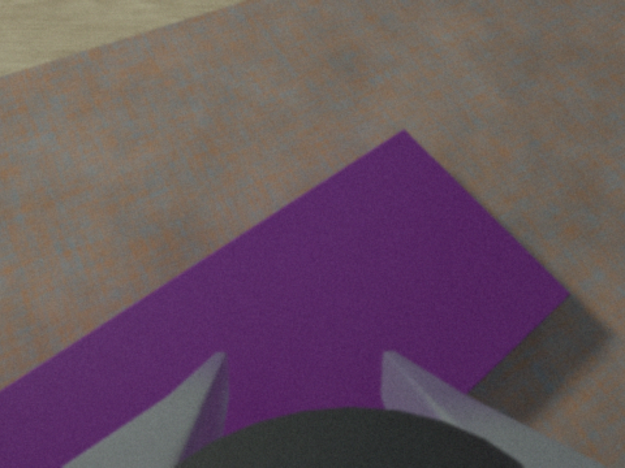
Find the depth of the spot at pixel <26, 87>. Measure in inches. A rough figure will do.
9 inches
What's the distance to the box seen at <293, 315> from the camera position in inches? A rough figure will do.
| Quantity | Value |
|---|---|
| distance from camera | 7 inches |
7 inches
